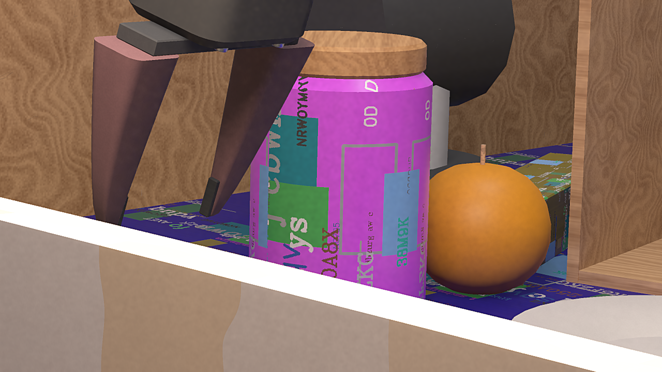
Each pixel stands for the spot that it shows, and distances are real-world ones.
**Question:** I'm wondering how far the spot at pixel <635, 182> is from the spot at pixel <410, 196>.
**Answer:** 218 mm

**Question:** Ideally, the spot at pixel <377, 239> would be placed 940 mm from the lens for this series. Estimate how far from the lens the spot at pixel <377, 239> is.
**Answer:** 939 mm

